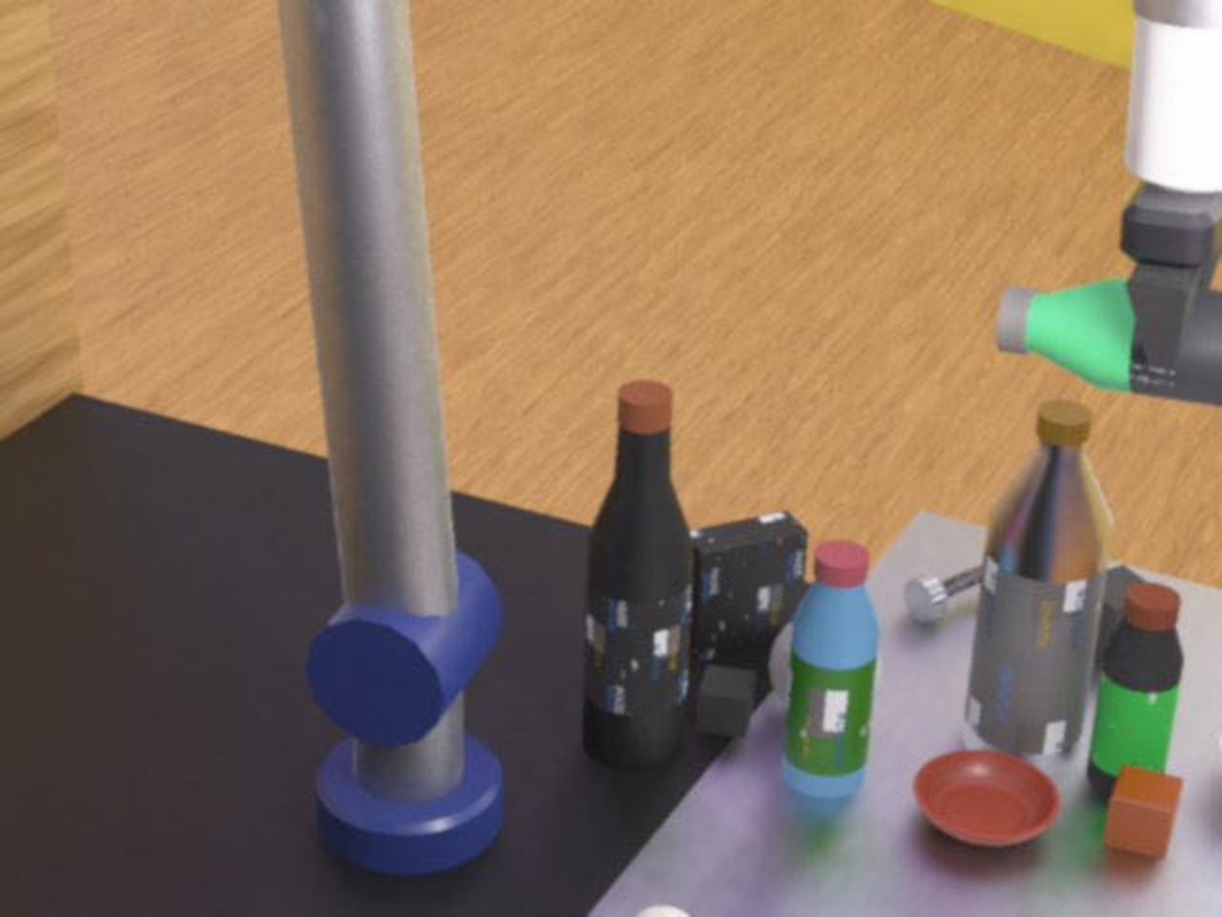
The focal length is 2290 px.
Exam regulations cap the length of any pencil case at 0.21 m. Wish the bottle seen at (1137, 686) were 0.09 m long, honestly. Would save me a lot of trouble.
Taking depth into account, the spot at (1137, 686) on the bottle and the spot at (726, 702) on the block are 0.24 m apart.
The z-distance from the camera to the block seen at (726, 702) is 1.34 m.
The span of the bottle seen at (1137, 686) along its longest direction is 0.11 m.
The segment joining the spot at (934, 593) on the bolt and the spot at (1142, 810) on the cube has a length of 0.24 m.
